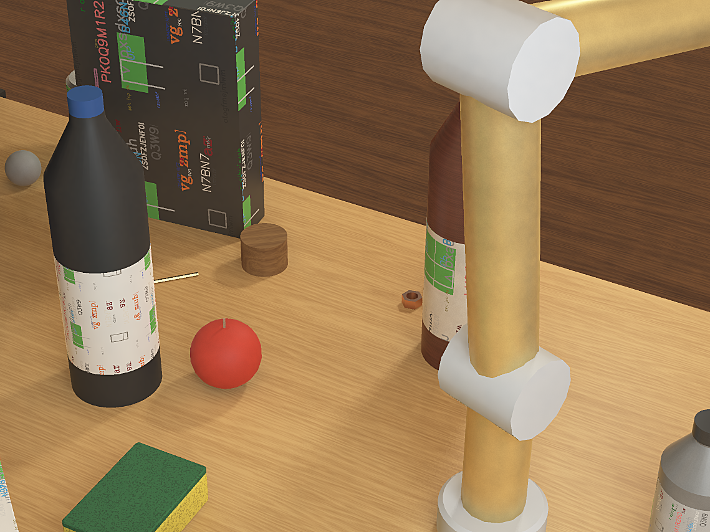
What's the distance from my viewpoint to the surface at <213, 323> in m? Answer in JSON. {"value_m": 1.318}
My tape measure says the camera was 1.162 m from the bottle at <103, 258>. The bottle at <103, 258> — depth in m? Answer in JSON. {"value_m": 1.162}
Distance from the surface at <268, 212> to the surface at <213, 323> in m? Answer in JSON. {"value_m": 0.295}
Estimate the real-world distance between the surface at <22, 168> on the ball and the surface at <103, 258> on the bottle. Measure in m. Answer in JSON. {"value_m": 0.433}
